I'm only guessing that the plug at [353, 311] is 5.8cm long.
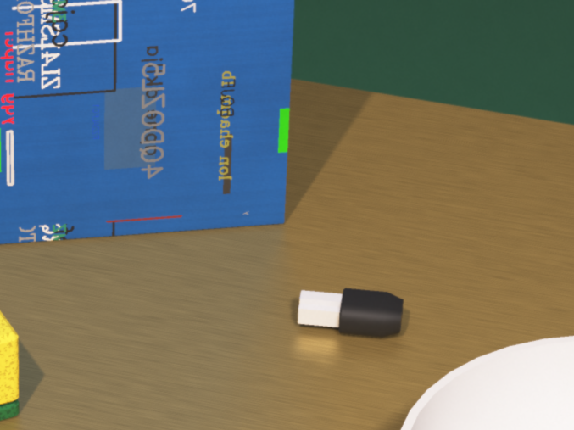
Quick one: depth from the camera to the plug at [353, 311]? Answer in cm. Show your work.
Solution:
Actual size ≈ 3.7 cm
Edges: (298, 307), (401, 316)
Size in pixels = √((401 − 298)² + (316 − 307)²) = 103 px
Focal length ≈ 3240 px
Distance = focal length × actual size / size in pixels = 3240 × 3.7 / 103 = 116.4 cm
